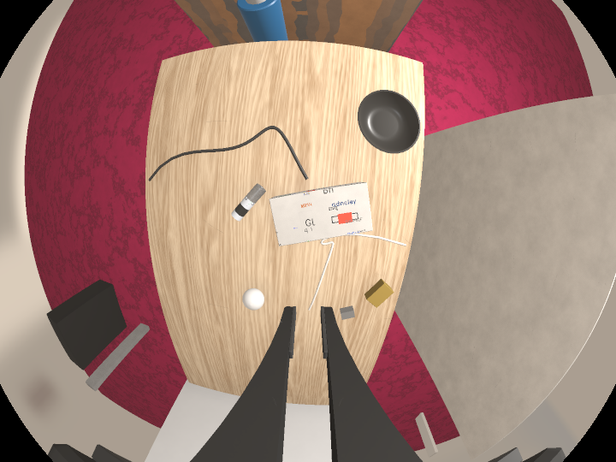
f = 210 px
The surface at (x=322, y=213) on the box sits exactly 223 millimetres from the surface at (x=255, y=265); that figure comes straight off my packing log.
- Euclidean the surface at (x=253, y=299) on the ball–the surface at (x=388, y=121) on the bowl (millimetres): 525
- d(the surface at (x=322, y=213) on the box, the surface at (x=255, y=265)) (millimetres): 223
